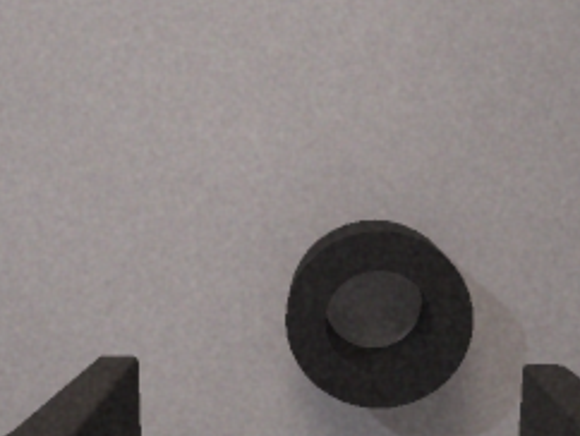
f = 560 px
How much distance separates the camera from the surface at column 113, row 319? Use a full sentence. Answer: Along the camera's viewing axis, the surface at column 113, row 319 is 194mm out.
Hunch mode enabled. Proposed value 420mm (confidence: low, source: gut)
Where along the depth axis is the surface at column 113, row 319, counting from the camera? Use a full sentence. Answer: The surface at column 113, row 319 is at a depth of 194mm.
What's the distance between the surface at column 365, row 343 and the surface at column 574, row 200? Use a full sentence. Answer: The segment joining the surface at column 365, row 343 and the surface at column 574, row 200 has a length of 81mm.
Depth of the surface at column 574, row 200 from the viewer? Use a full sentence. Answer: The surface at column 574, row 200 sits 179mm from the camera.
